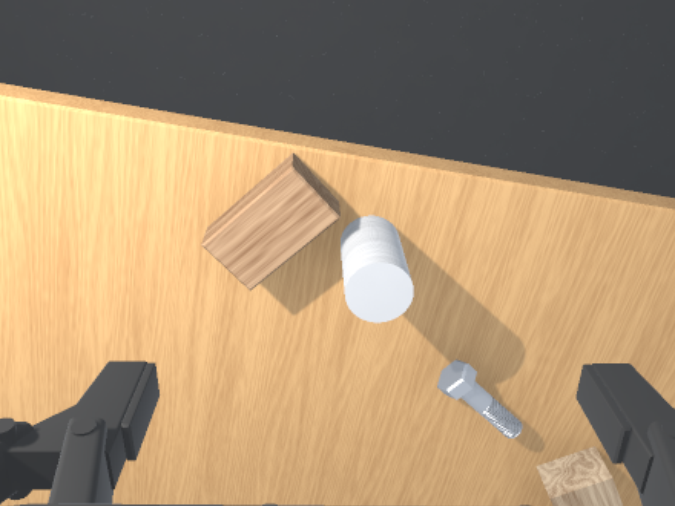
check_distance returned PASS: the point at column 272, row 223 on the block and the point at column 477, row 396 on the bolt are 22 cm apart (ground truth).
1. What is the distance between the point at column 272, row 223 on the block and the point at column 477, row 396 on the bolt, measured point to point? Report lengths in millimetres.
No need to estimate: it's 220 mm.
